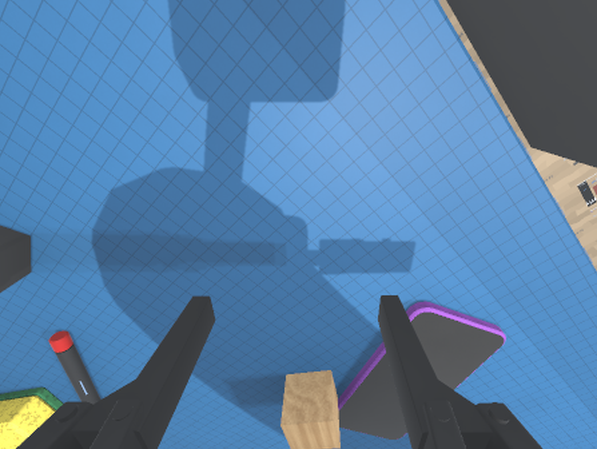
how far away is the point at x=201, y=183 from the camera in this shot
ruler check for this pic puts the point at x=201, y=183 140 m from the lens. About 140 mm, going by the photo. Is 140 m a typo?
